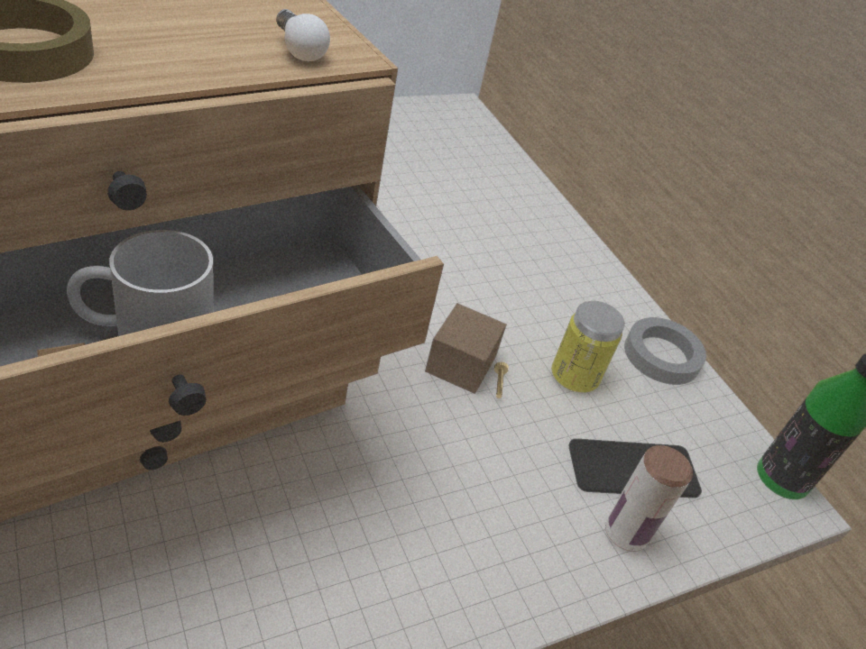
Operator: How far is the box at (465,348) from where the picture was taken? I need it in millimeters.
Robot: 1004
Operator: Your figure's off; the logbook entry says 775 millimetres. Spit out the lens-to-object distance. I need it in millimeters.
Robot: 775
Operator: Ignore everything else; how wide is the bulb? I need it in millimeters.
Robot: 27
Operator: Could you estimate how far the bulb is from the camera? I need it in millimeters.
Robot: 498
